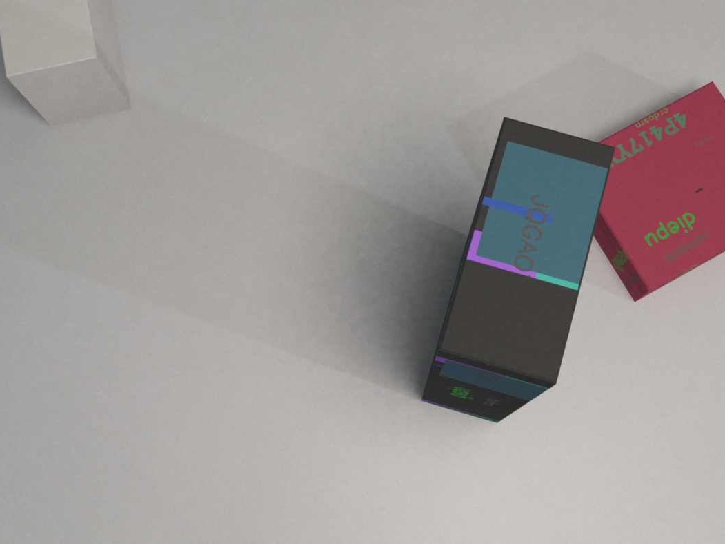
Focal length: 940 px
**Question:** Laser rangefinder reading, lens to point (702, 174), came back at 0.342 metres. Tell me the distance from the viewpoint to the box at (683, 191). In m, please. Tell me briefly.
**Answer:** It's 0.341 metres away.

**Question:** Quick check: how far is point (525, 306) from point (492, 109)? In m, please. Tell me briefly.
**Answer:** It comes to 0.165 metres.

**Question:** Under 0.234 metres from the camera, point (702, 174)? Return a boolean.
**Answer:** False

